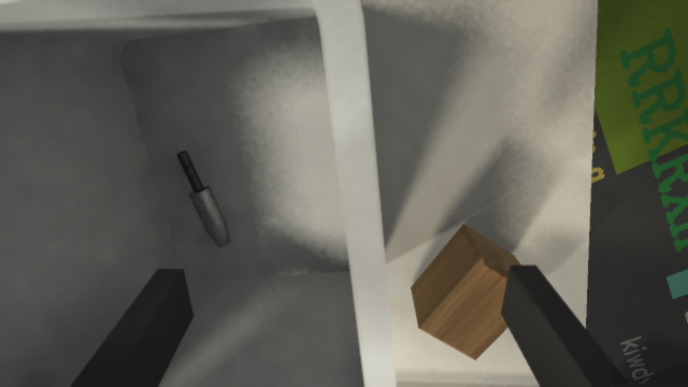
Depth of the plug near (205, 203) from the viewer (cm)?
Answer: 12.9 cm
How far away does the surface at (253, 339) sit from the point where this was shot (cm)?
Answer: 11.4 cm
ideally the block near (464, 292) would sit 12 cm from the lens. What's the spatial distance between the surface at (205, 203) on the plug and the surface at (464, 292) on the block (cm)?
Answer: 8.8 cm
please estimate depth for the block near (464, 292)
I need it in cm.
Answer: 11.8 cm
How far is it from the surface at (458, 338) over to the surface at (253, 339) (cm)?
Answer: 6.4 cm
